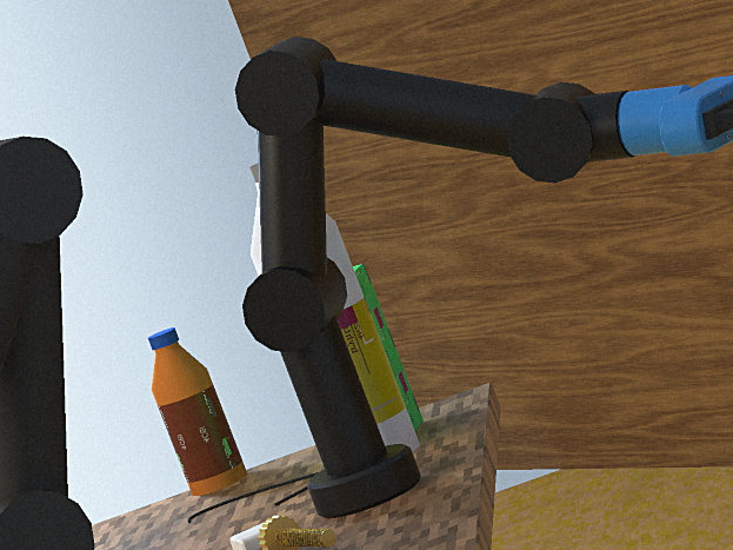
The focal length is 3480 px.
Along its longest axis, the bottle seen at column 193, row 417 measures 17 cm.
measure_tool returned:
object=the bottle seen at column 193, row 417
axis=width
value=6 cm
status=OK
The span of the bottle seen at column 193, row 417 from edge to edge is 6 cm.
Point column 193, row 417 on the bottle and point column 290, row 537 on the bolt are 52 cm apart.
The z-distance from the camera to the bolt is 311 cm.
